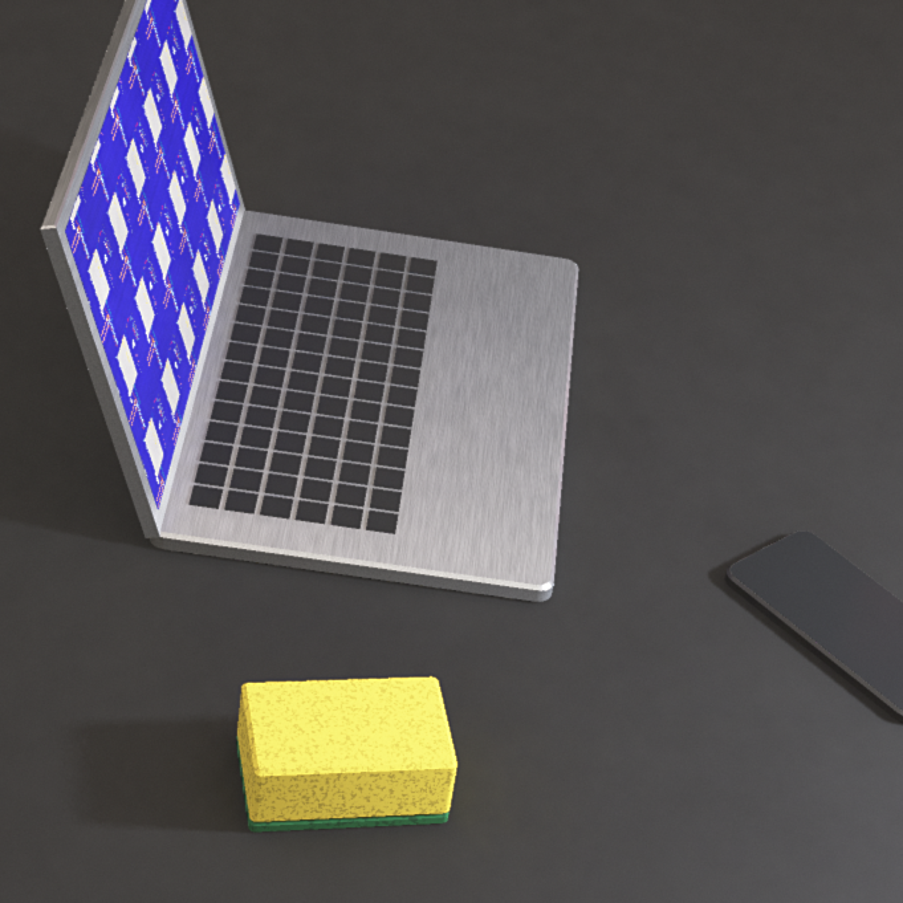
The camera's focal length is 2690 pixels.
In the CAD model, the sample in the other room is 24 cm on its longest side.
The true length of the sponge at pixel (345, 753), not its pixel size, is 10 cm.
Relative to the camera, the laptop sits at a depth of 155 cm.
